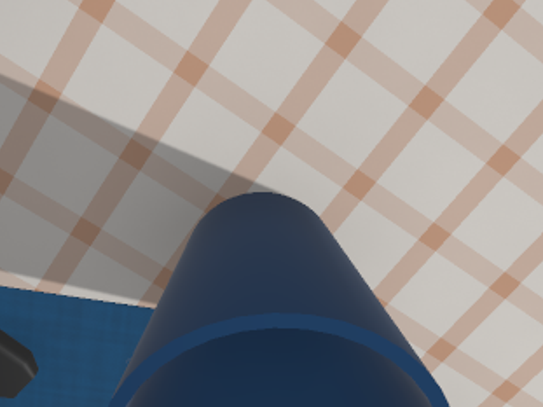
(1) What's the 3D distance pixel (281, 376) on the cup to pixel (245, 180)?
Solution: Approx. 0.061 m
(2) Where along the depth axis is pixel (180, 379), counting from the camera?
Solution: Approx. 0.162 m
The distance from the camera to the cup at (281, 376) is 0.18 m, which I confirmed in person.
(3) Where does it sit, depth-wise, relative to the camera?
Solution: 0.18 m
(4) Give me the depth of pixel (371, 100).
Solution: Approx. 0.181 m
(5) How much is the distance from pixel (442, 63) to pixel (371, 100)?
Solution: Approx. 0.022 m
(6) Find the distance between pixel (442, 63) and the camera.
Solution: Approx. 0.179 m
